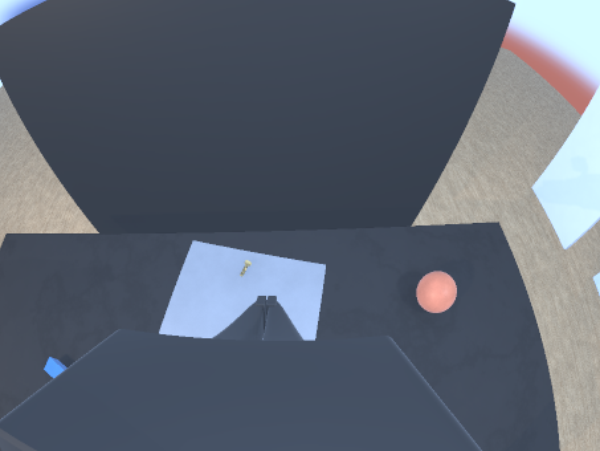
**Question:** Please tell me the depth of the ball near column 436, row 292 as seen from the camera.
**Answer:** Around 39 cm.

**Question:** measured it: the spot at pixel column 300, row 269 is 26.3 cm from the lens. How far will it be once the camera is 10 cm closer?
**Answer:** That would be 16.3 cm.

